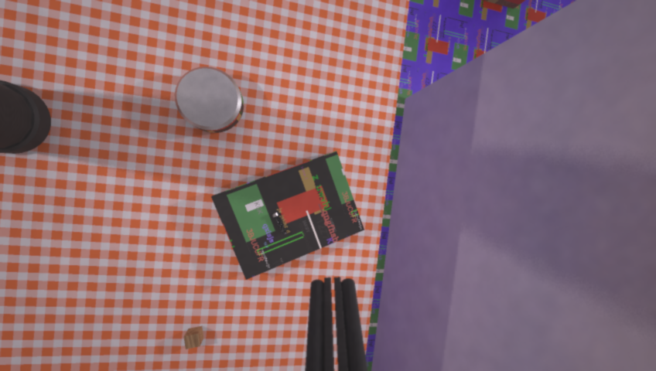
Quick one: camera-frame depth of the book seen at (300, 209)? 381 mm.
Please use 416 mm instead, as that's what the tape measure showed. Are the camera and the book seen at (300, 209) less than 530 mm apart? Yep.
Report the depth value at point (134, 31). 389 mm.
